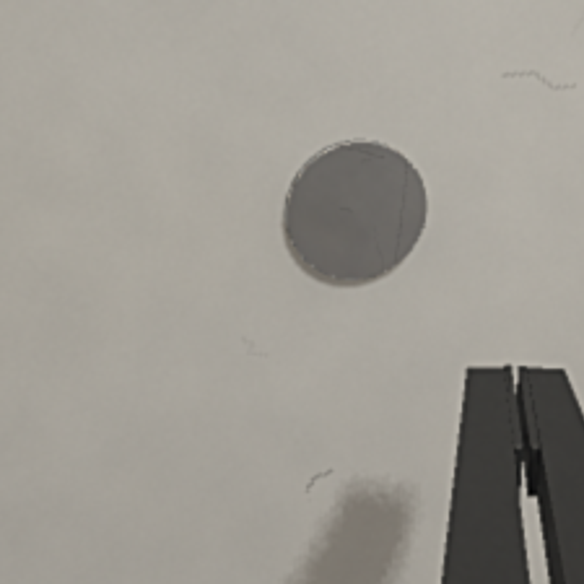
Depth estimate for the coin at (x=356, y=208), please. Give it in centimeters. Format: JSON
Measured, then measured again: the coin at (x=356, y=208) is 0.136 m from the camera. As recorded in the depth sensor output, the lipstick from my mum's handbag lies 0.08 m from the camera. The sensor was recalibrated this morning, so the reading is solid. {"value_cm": 13.6}
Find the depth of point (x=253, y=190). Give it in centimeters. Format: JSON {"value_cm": 13.4}
